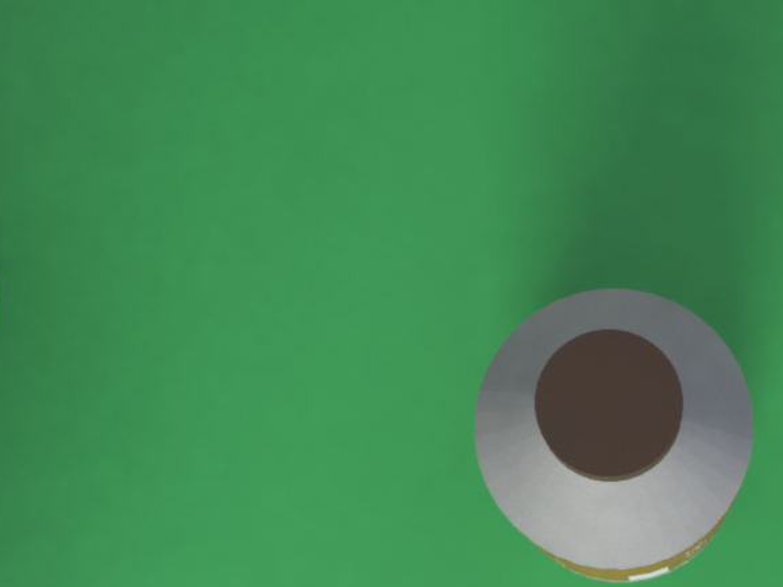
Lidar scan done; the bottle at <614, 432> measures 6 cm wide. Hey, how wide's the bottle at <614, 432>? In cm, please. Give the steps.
Real size = 6.0 cm (from the question)
There's nothing to calculate: the width is 6.0 cm.
